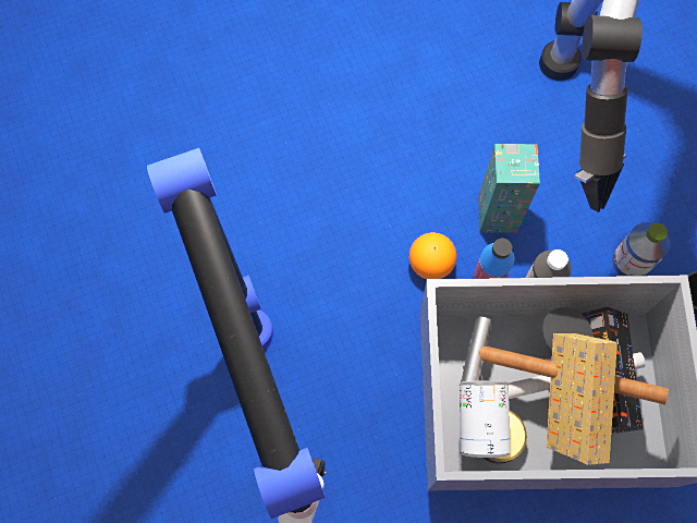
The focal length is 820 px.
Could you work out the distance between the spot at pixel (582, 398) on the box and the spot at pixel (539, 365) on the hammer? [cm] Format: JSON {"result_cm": 8.8}
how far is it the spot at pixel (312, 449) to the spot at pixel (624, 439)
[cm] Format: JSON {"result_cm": 51.1}
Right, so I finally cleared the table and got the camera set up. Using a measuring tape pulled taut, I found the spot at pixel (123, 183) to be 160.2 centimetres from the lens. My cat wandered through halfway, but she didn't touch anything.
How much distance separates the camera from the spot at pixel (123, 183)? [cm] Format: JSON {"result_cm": 160.2}
